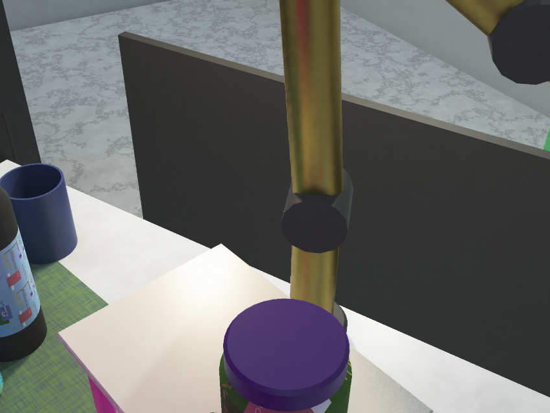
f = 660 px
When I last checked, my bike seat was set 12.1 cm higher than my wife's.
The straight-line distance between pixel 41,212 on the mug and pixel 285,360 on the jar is 57.6 cm.
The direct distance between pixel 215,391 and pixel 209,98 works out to 75.7 cm.
